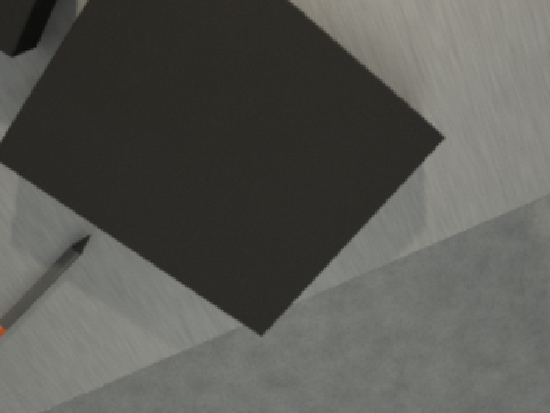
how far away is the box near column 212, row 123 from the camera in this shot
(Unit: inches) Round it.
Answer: Around 15 in.
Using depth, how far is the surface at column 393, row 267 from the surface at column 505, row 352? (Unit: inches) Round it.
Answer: Around 15 in, point to point.
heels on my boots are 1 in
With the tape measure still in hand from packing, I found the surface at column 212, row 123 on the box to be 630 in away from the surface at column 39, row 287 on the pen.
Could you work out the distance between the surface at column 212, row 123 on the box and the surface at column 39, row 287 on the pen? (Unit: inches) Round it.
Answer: That 630 in doesn't fit this picture. I'd estimate 8 in.
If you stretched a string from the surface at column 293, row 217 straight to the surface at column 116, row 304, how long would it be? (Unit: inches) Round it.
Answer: Roughly 7 in.
